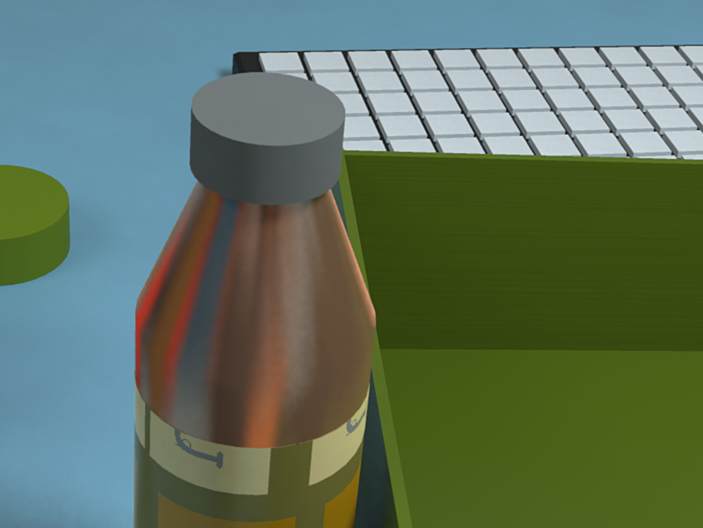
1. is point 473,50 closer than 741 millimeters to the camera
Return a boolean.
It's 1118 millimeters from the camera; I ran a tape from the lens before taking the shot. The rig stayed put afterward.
False
